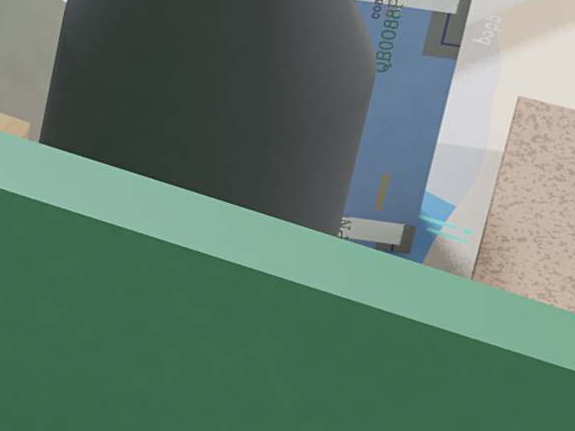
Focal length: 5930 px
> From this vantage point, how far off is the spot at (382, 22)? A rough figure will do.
1.9 metres.
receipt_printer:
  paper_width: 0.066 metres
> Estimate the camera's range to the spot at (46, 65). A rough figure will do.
1.9 metres.
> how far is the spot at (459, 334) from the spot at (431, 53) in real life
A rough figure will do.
0.7 metres.
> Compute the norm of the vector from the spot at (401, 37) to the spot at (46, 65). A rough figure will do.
0.1 metres.
